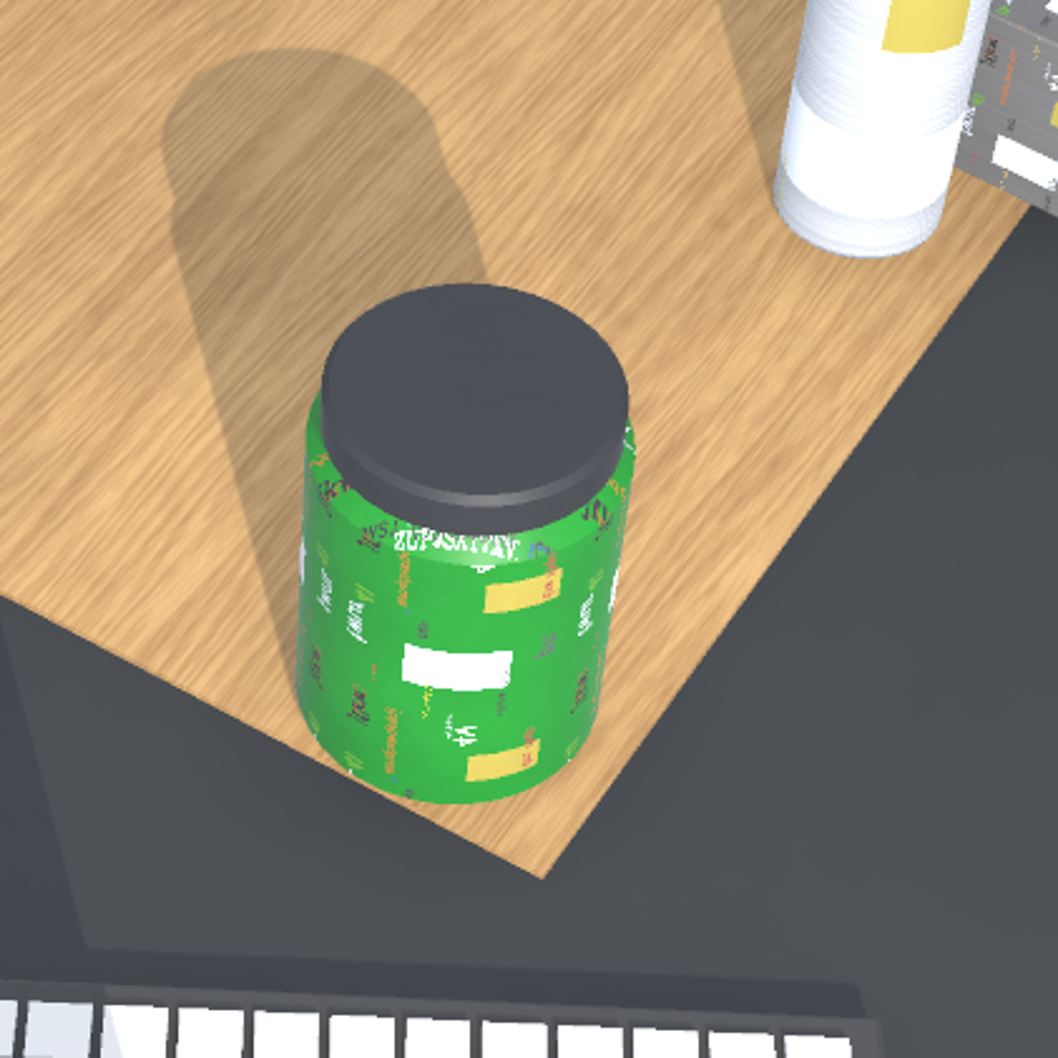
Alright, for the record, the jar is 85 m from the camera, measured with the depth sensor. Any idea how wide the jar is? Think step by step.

85 m can't be right, so I'll go by the picture.
Distance ~ 85.2 cm
Edge pixels: (303, 537), (620, 550)
Span in the image = sqrt((620 - 303)**2 + (550 - 537)**2) = 317 px
Focal length ~ 3340 px
True span = distance * span in the image / focal length = 85.2 * 317 / 3340 = 8.1 cm
